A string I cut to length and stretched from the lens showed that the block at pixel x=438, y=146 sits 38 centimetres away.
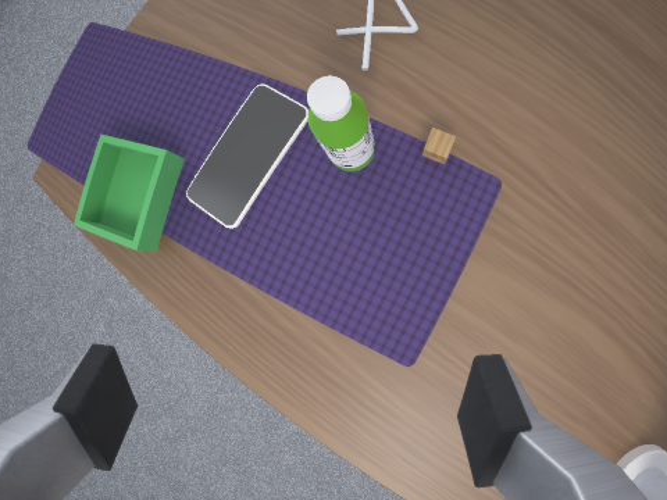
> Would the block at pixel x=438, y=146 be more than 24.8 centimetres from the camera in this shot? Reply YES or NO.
YES
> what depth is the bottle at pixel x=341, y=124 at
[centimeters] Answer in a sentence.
That's 30 centimetres.
